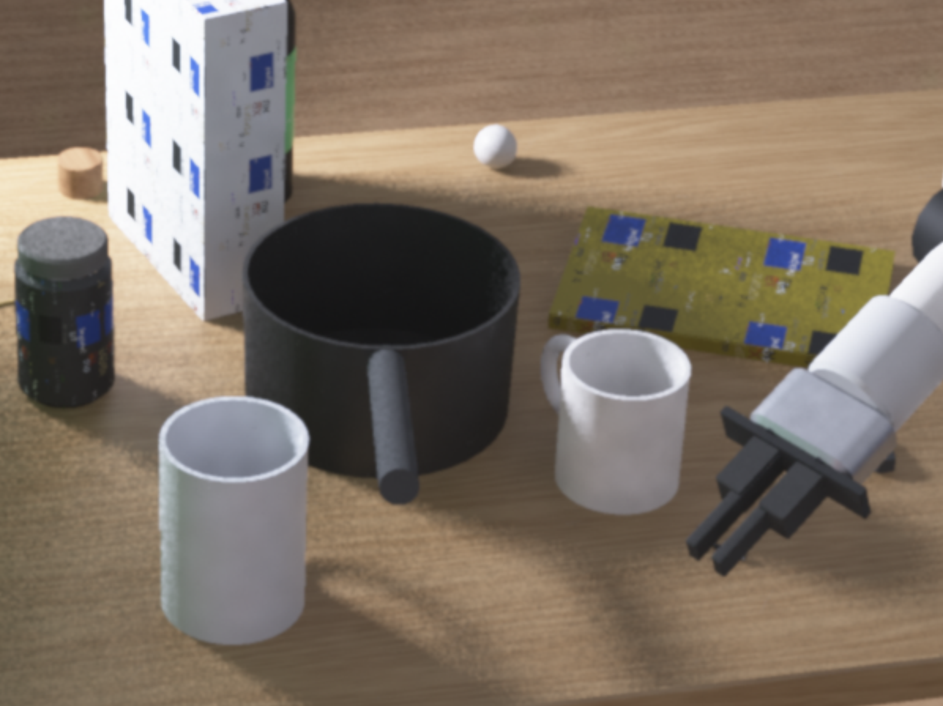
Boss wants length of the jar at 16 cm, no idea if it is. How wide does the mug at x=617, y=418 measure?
That'd be about 7 cm.
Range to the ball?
That's 209 cm.
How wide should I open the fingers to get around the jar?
Around 6 cm, I'd say.
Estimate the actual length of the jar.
Around 12 cm, longest side.
